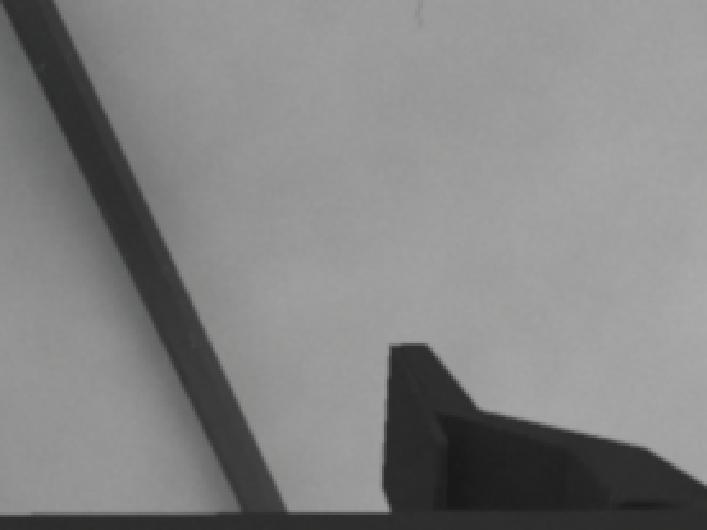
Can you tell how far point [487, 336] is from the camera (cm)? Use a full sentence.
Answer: Along the camera's viewing axis, point [487, 336] is 19.5 centimeters out.
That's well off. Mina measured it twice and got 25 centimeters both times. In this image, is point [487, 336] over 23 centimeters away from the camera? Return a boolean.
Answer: true
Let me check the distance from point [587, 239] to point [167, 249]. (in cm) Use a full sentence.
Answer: The direct distance between point [587, 239] and point [167, 249] works out to 9 centimeters.
